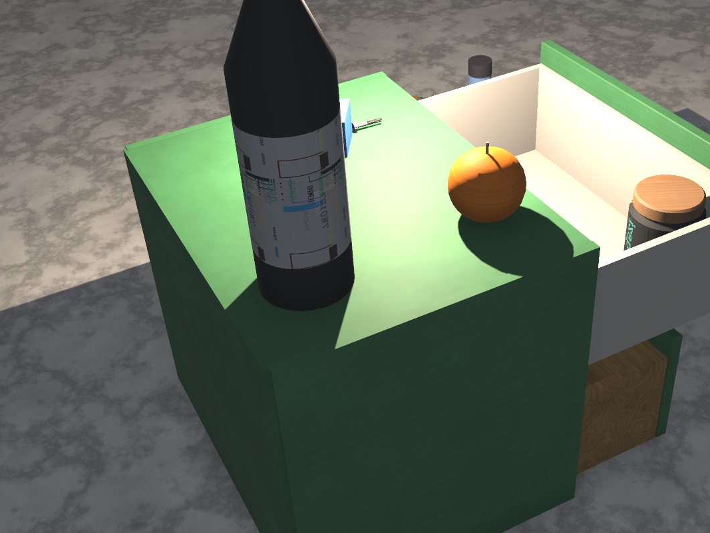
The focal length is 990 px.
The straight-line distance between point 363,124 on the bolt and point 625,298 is 29.7 centimetres.
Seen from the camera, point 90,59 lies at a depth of 185.5 centimetres.
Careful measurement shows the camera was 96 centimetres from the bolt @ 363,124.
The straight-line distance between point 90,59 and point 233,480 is 111.4 centimetres.
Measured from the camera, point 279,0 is 62.4 centimetres away.
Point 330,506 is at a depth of 80.5 centimetres.
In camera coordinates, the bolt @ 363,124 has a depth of 96 centimetres.
